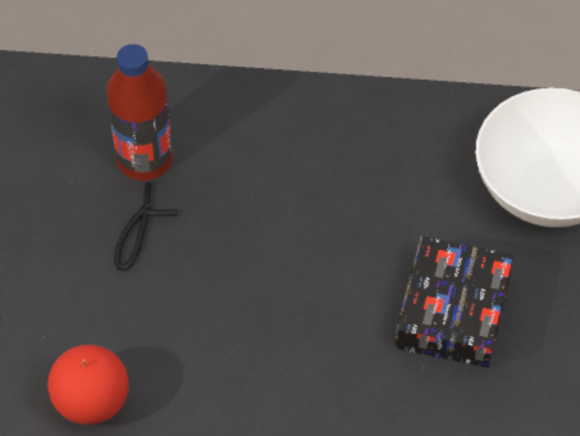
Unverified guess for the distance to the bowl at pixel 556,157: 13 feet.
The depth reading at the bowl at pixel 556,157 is 7 feet.
